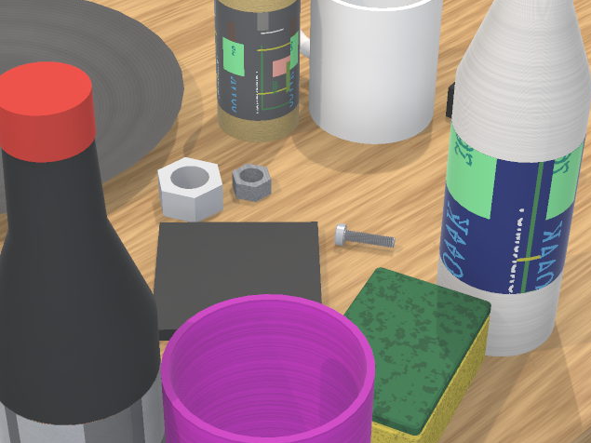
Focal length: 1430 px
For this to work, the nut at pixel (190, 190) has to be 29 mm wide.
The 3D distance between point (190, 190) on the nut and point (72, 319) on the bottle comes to 290 mm.
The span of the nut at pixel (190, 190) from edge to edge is 33 mm.
